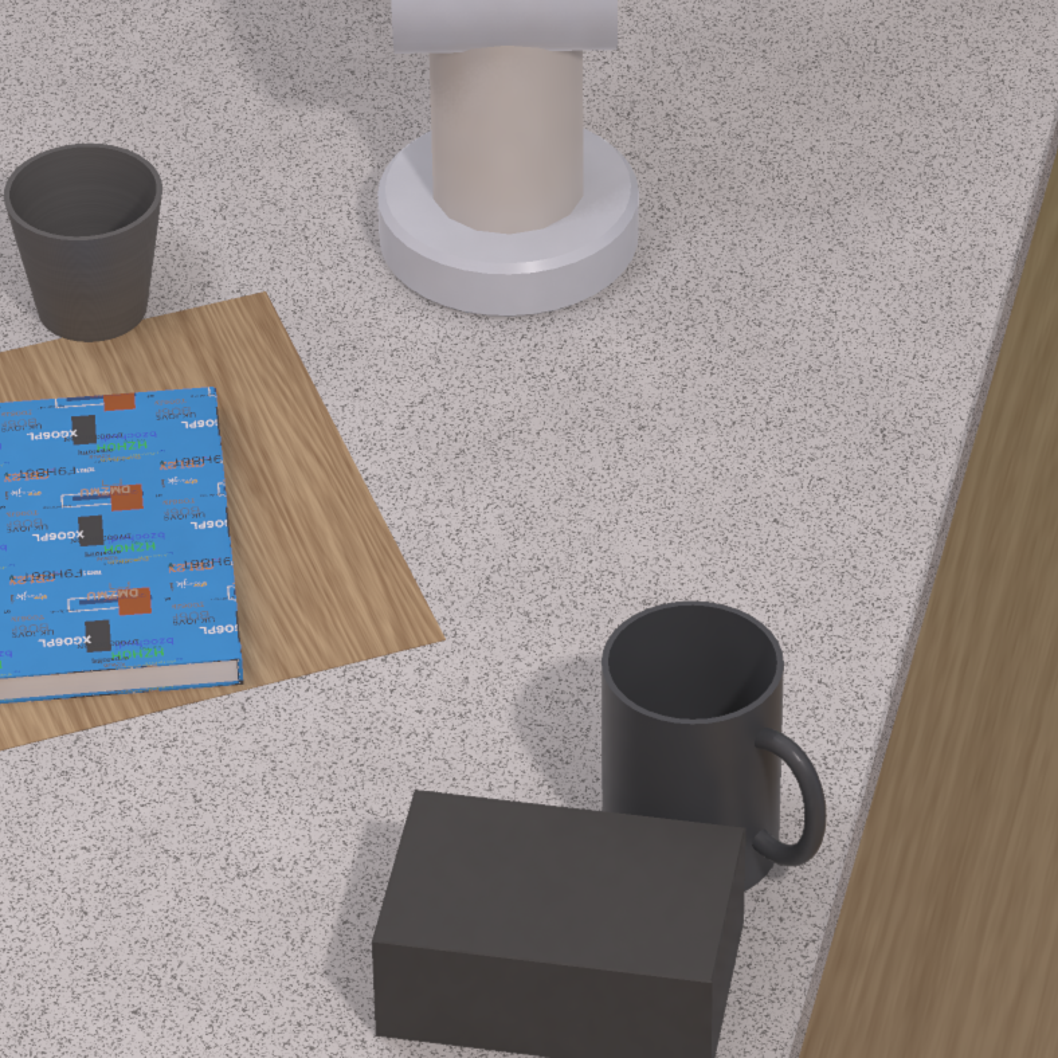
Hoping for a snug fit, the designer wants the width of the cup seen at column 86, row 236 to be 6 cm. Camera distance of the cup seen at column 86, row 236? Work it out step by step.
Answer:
Real span ~ 7.0 cm
Opposite edges: (16, 243), (155, 243)
Span in pixels = 155 - 16 = 139 px
Focal length ~ 5520 px
Distance from the camera = focal length * real span / span in pixels = 5520 * 7.0 / 139 = 278.0 cm
